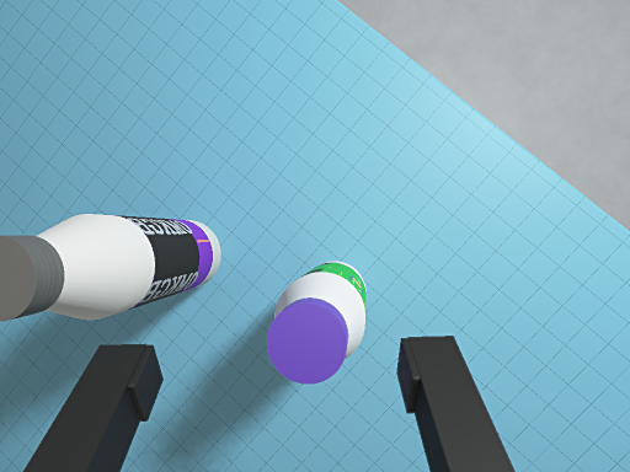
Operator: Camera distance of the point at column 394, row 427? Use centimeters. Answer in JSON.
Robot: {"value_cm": 26.9}
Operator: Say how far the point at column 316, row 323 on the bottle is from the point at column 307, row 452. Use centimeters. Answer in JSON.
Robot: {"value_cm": 17.5}
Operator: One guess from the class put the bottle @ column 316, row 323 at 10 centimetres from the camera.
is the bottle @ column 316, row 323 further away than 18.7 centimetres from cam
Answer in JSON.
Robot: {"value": false}
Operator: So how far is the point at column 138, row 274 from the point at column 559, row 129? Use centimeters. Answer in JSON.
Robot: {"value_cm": 103}
